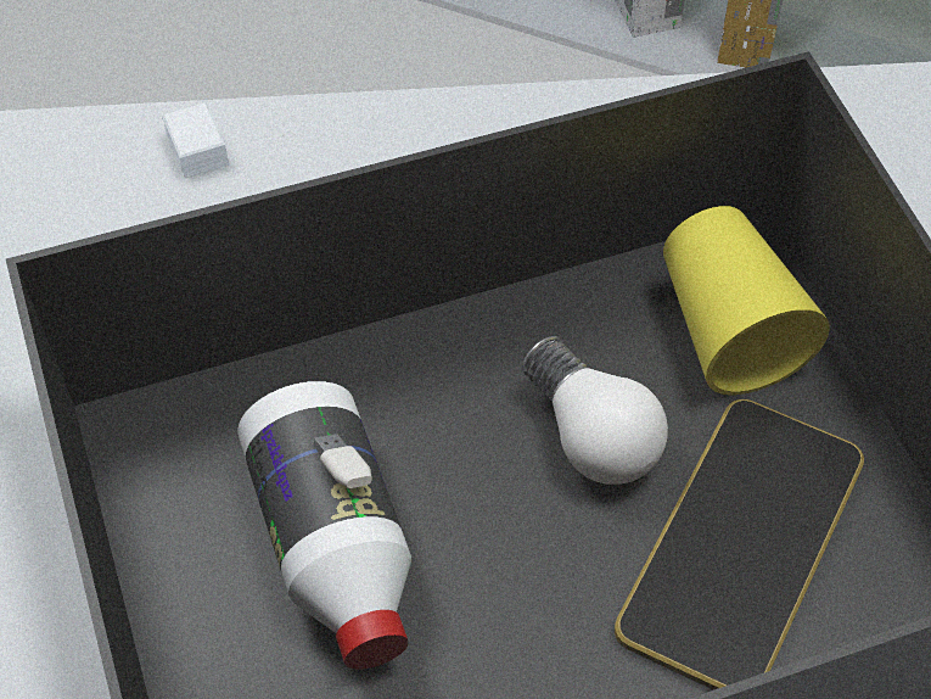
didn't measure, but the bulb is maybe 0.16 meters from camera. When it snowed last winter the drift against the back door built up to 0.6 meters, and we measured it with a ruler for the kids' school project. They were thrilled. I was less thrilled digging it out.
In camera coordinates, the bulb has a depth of 0.73 meters.
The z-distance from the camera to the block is 0.86 meters.
